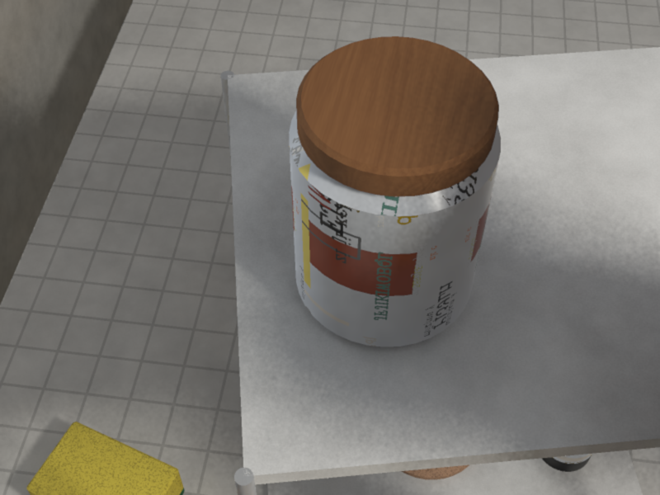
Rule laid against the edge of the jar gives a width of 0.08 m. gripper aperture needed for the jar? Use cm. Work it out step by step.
Physical span = 8.0 cm (your figure)
No estimate is needed, so the answer is 8.0 cm.
